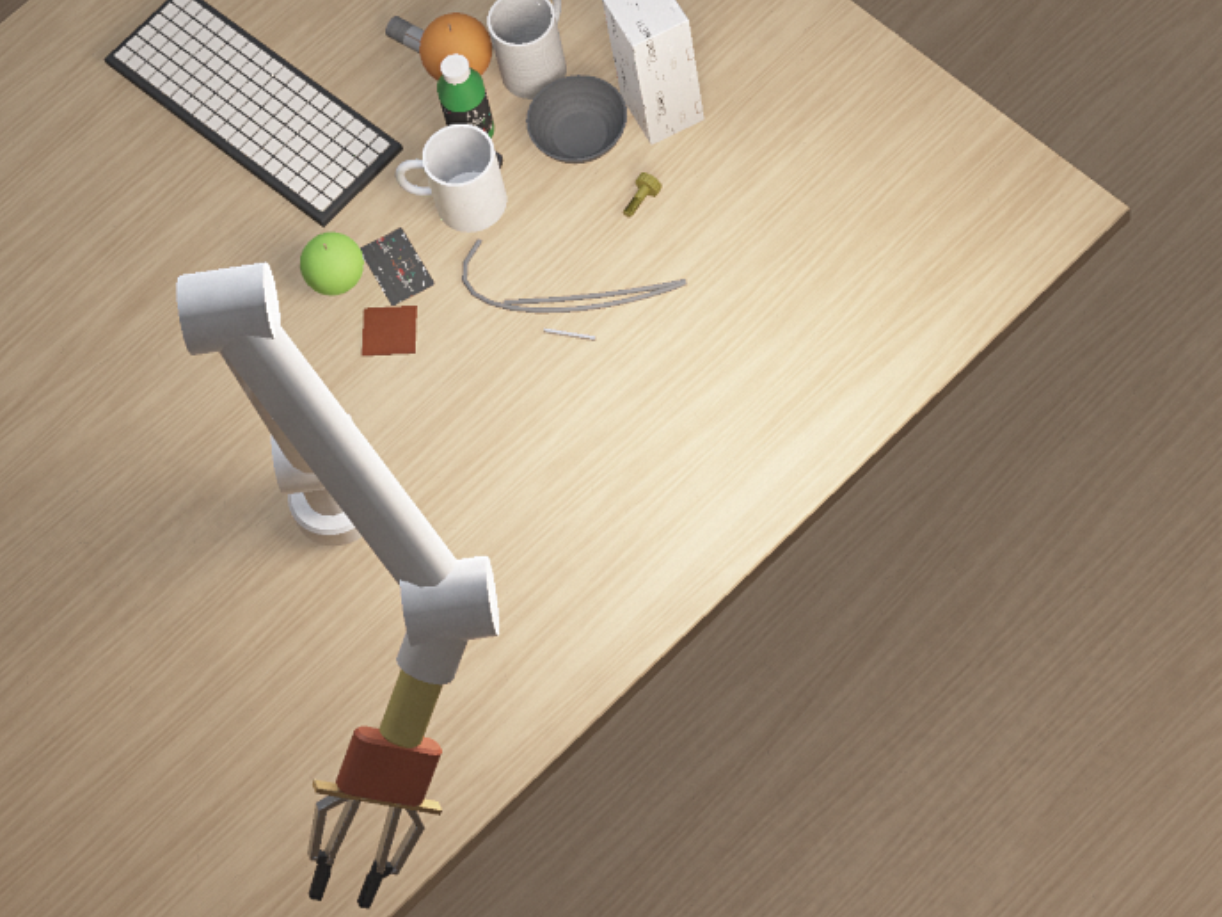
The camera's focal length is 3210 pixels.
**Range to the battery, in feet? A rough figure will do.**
12 ft.

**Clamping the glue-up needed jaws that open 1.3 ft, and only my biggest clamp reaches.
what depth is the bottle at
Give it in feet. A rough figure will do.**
11 ft.

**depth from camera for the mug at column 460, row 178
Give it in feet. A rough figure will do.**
12 ft.

